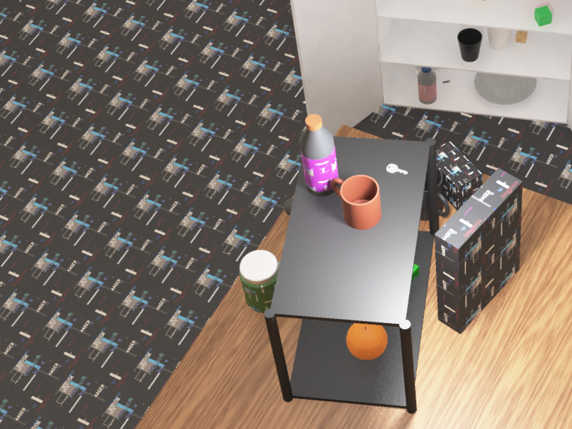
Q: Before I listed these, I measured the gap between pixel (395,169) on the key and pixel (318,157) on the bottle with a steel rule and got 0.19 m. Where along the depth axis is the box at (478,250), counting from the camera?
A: 2.66 m.
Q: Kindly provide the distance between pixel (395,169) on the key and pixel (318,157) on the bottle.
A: Straight line: 0.19 m.
